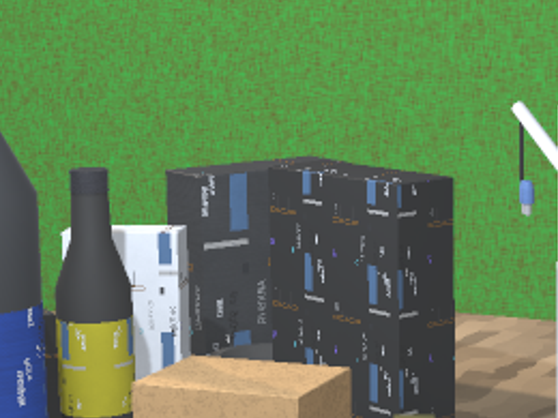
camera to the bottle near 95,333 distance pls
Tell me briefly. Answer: The range from the camera to the bottle near 95,333 is 1.52 m.
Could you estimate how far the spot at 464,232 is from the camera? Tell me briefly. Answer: The range from the camera to the spot at 464,232 is 4.93 m.
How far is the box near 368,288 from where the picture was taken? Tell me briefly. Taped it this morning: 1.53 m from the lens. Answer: The distance from the camera to the box near 368,288 is 1.53 m.
